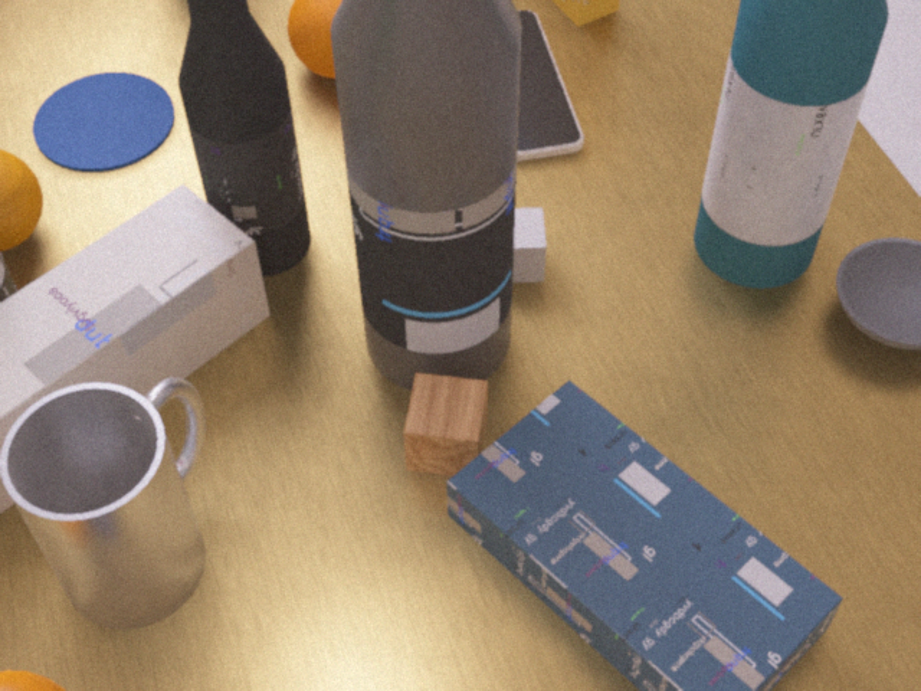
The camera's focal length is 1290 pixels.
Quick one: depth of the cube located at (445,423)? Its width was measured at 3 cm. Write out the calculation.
Actual size ≈ 3.0 cm (given)
Edges: (407, 421), (485, 430)
Apparent size = √((485 - 407)² + (430 - 421)²) = 79 px
Depth = focal length × actual size / apparent size = 1290 × 3.0 / 79 = 49.0 cm
